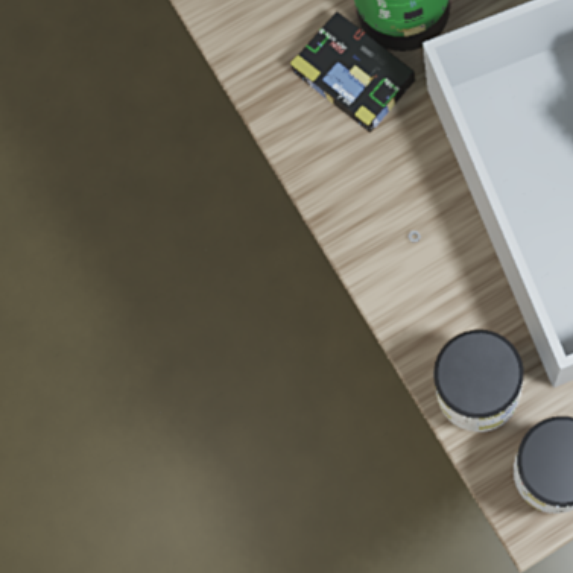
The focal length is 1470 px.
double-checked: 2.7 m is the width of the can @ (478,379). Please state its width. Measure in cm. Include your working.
2.7 m can't be right, so I'll go by the picture.
Depth ≈ 119.9 cm
Endpoints: (435, 380), (522, 380)
Span in pixels = 522 − 435 = 87 px
Actual span = depth × span in pixels / focal length = 119.9 × 87 / 1470 = 7.1 cm
